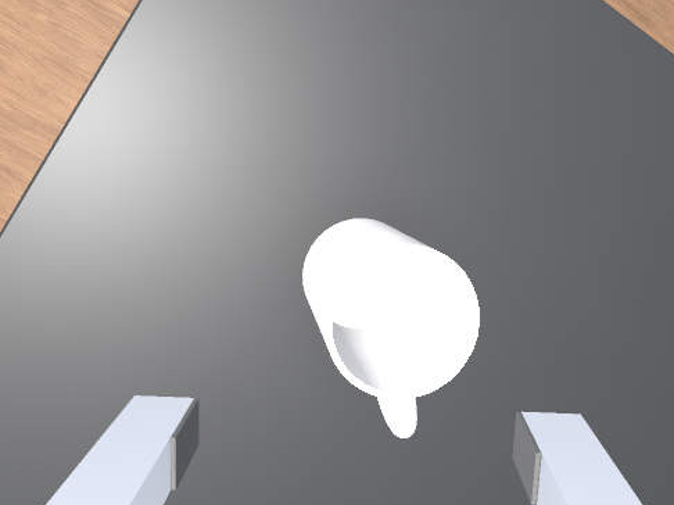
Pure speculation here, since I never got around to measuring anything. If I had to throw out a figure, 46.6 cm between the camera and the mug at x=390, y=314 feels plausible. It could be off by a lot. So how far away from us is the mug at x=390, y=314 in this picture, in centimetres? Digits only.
39.7

